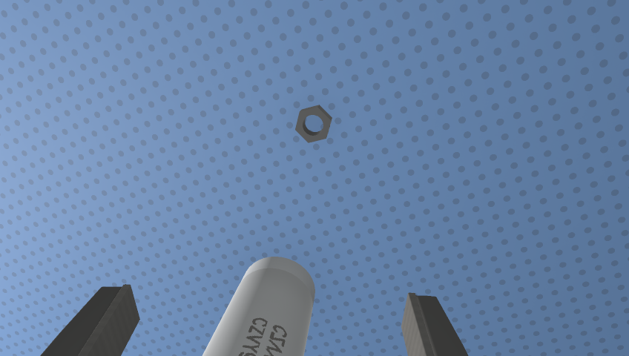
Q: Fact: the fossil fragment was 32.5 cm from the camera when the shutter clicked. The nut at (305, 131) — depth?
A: about 22.2 cm
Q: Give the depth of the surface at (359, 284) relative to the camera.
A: about 26.2 cm
